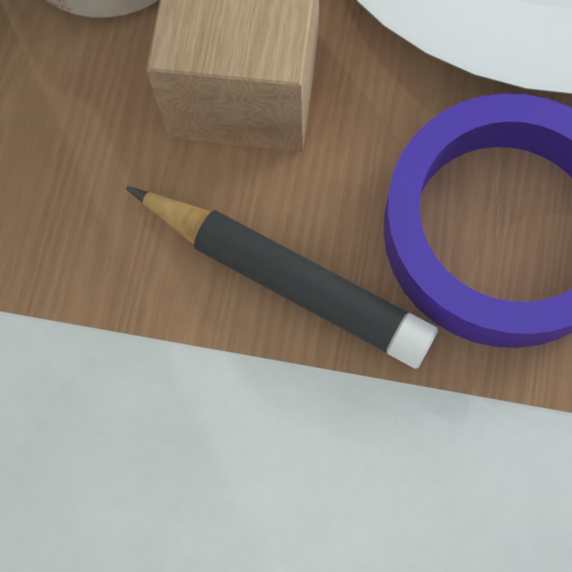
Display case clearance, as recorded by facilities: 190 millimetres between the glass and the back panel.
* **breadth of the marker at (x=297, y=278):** 18 millimetres.
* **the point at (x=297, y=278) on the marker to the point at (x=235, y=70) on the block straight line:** 83 millimetres.
